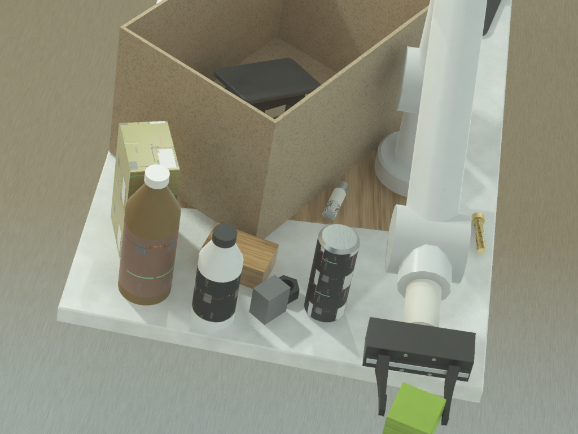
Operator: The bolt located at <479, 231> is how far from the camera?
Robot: Around 2.41 metres.
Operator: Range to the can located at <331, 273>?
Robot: 2.2 metres, roughly.
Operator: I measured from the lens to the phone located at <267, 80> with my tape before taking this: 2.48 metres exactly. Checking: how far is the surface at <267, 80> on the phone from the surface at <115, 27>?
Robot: It comes to 1.71 metres.
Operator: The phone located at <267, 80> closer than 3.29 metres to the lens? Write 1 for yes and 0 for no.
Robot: 1
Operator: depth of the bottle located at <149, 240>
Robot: That's 2.17 metres.
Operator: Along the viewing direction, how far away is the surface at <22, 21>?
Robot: 4.1 metres from the camera.
